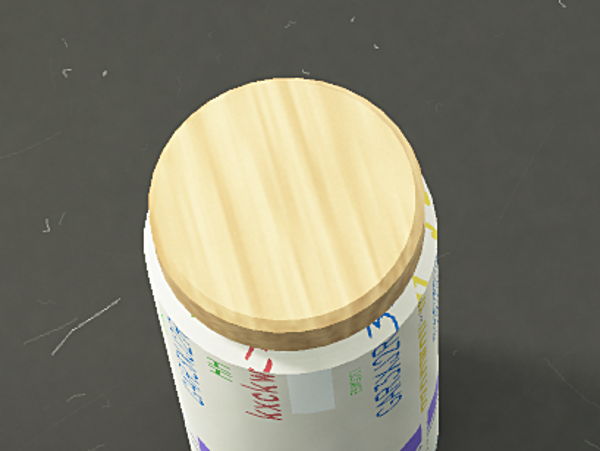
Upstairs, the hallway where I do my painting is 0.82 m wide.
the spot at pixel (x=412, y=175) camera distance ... 0.624 m.
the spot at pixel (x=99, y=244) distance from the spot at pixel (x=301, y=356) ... 0.168 m.
